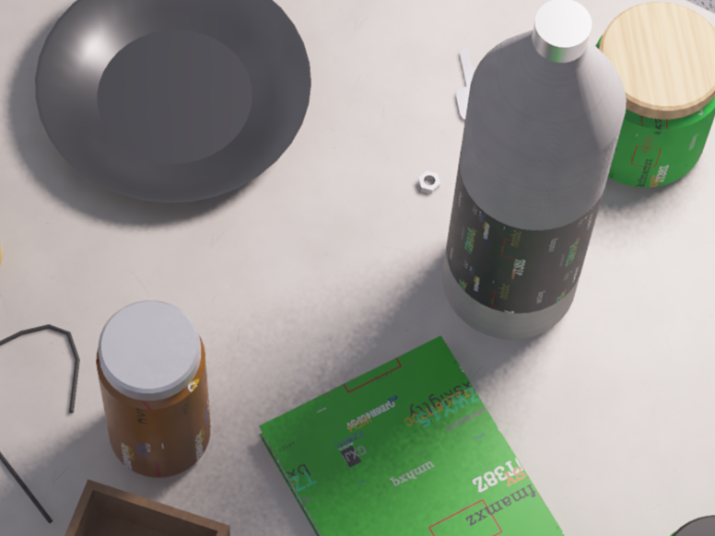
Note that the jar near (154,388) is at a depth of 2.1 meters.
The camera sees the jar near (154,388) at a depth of 2.1 meters.
